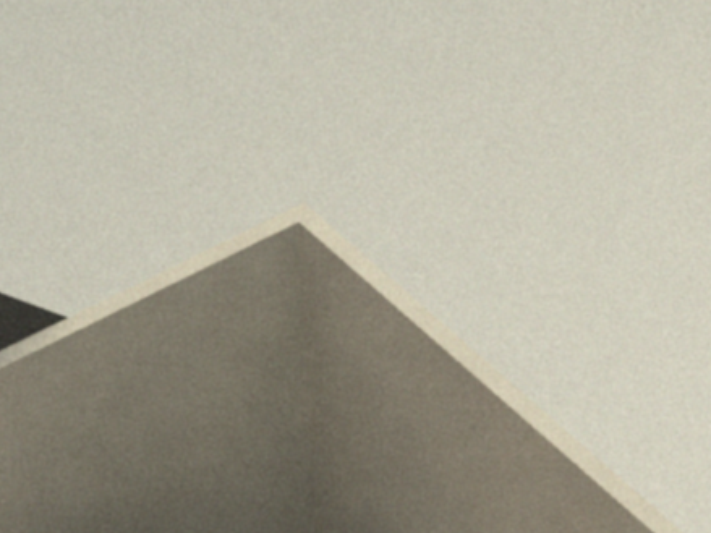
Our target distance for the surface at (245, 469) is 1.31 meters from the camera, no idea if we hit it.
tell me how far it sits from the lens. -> 1.64 meters
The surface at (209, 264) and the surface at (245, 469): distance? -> 0.12 meters
